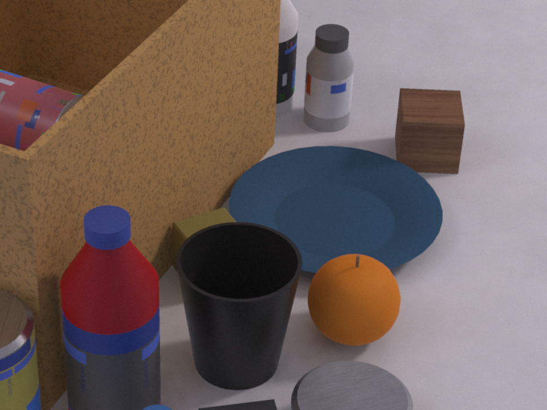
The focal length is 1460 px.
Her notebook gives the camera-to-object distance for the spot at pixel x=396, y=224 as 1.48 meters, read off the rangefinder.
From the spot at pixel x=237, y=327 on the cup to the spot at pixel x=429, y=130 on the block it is 0.4 meters.
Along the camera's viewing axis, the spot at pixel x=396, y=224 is 1.48 meters out.
